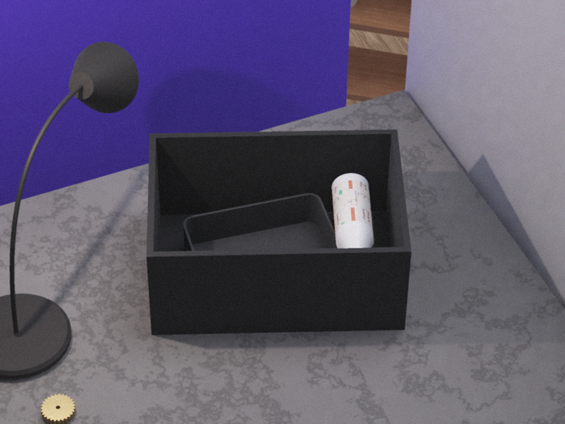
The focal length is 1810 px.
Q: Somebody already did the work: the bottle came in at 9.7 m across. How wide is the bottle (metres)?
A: That 9.7 m doesn't fit this picture. I'd estimate 0.06 m.
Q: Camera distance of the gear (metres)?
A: 2.59 m
